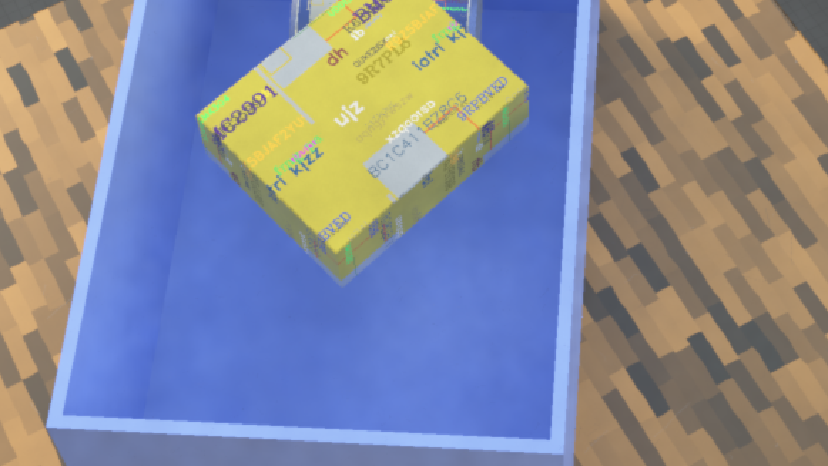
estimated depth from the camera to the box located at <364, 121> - 117 cm.
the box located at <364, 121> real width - 15 cm.
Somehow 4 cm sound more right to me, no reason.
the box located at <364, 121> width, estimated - 15 cm.
